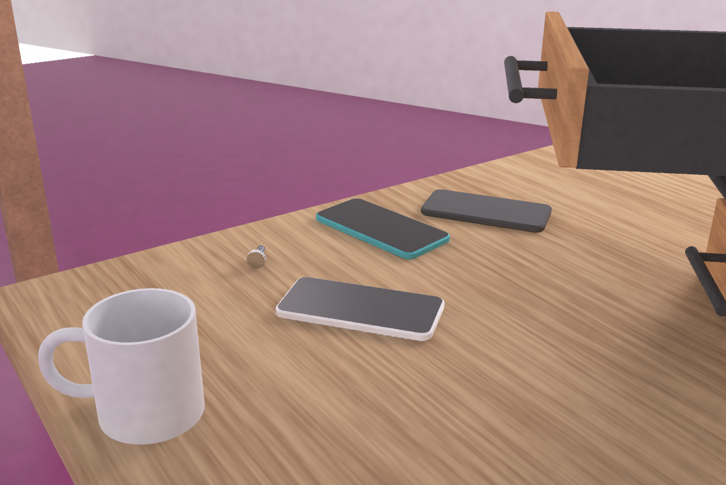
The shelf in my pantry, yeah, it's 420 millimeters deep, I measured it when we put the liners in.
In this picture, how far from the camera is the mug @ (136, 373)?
546 millimeters.
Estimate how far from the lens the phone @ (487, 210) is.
929 millimeters.
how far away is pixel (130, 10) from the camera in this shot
4655 millimeters.
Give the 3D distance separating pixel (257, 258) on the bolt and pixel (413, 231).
176 millimeters.
